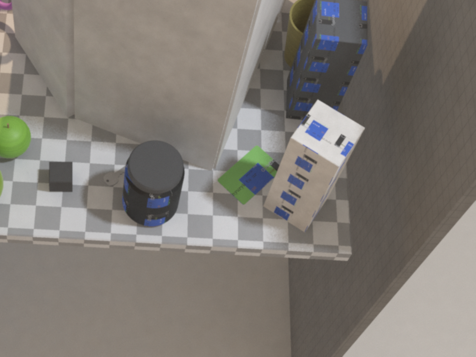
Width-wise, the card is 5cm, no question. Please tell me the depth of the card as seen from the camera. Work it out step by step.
Actual span = 5.0 cm (given)
Opposite edges: (238, 161), (262, 188)
Span in pixels = sqrt((262 - 238)^2 + (188 - 161)^2) = 36 px
Focal length ≈ 1000 px
Distance from the camera = focal length * actual span / span in pixels = 1000 * 5.0 / 36 = 138.9 cm
